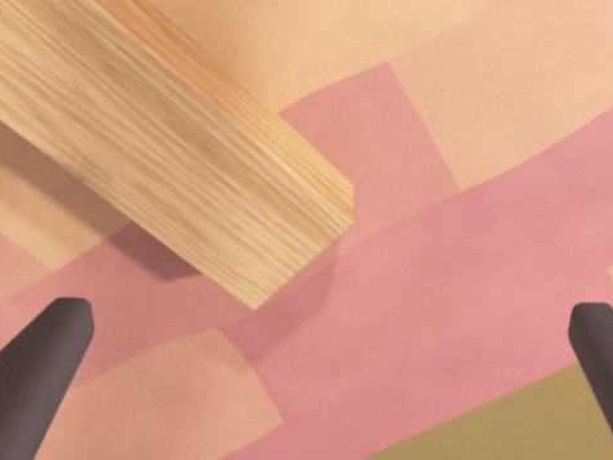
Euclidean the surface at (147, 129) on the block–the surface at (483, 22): 4.2 inches.
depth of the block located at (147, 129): 8.6 inches.
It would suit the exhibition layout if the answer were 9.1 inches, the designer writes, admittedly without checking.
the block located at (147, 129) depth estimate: 8.6 inches.
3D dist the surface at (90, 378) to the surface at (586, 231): 8 inches.
